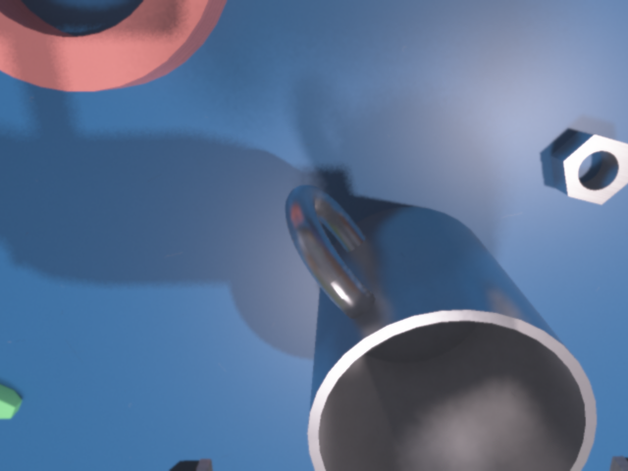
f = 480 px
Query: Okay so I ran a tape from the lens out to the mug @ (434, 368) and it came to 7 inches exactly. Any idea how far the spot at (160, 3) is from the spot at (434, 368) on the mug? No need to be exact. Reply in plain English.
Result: 6 inches
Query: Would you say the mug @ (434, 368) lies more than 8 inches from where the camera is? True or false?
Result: false
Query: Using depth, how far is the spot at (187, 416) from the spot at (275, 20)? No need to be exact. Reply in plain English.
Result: Straight line: 6 inches.
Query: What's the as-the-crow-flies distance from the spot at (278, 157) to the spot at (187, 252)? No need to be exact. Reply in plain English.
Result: It comes to 2 inches.
